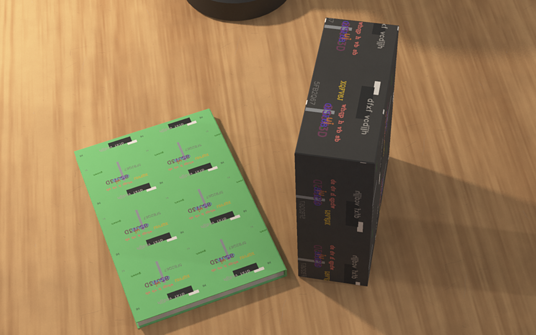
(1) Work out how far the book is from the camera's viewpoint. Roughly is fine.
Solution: 1.08 m
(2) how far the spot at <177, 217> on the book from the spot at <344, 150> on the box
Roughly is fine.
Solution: 0.24 m
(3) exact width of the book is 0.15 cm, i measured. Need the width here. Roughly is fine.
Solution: About 0.15 m, going by the photo. Is 0.15 cm a typo?
